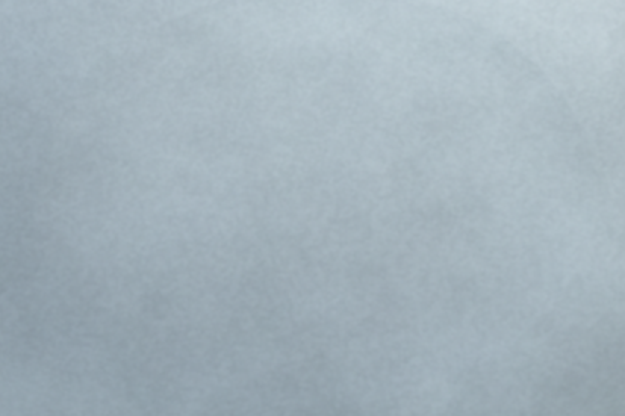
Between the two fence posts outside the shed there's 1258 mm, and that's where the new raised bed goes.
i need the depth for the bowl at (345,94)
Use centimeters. around 32.1 centimetres
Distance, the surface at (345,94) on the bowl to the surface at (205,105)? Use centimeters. around 2 centimetres
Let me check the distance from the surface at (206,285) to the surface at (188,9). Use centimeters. around 5.1 centimetres
